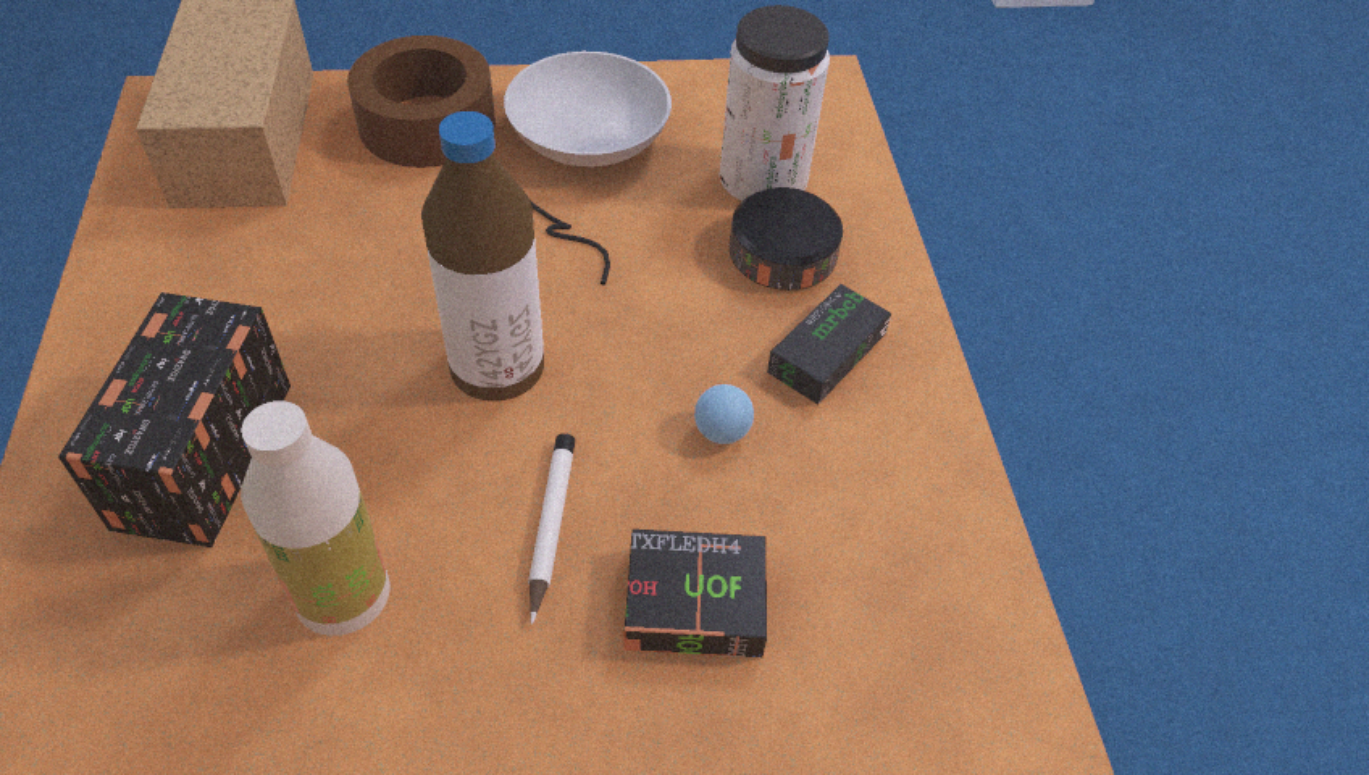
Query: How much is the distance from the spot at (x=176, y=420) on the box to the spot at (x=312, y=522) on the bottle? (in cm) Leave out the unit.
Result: 14.2
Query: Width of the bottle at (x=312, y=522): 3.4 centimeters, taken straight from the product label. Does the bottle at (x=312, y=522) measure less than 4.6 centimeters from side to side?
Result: Yes
